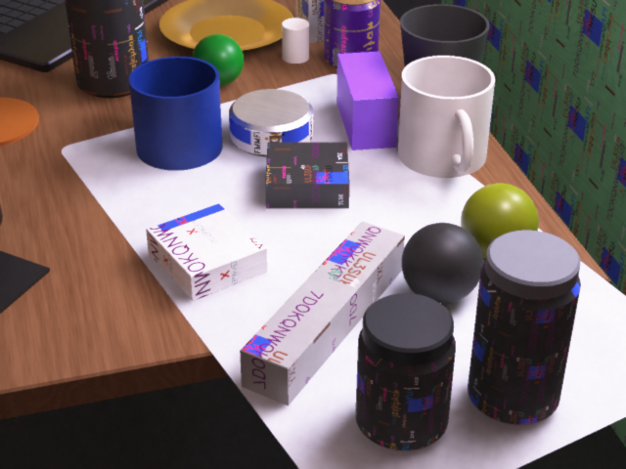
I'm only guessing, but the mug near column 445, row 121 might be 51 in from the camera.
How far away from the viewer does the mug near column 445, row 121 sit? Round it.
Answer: 41 in
